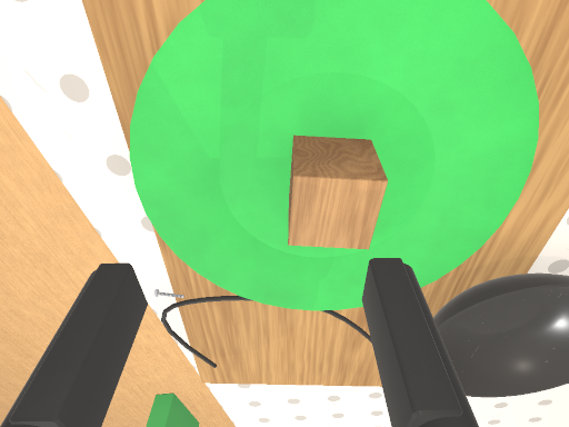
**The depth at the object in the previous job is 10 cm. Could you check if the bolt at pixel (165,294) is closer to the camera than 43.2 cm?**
yes

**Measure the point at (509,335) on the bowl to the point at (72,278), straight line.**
~144.8 cm

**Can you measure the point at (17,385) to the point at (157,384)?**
~79.7 cm

